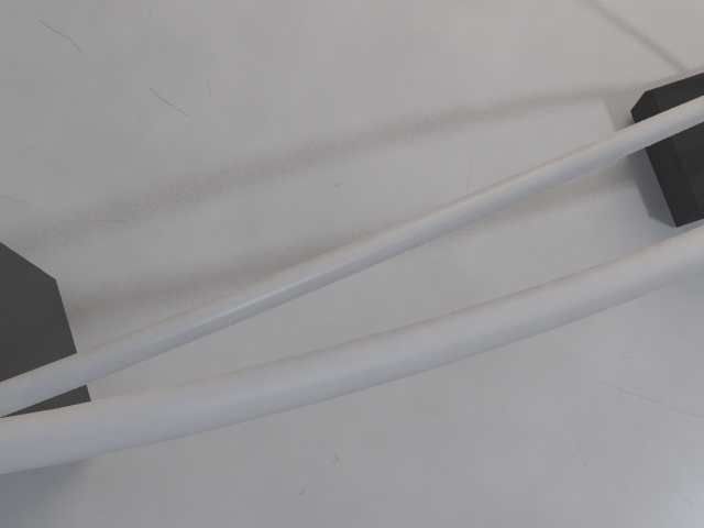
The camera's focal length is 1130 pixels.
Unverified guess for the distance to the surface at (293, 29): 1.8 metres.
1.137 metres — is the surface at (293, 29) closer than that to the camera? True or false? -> true
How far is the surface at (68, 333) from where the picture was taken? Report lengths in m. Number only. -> 0.43
